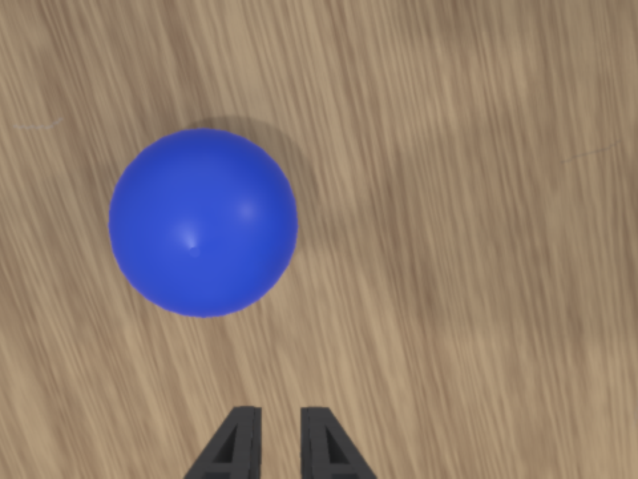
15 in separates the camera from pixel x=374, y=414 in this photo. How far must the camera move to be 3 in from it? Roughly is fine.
12 in
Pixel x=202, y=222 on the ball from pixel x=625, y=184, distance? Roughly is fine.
8 in
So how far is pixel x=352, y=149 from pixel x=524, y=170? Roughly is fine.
3 in
